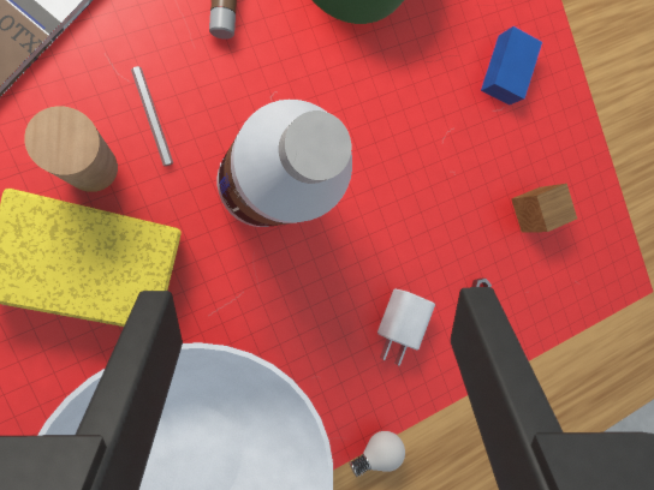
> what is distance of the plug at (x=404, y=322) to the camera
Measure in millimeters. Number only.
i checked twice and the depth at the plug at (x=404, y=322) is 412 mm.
412
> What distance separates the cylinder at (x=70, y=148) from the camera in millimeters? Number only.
272
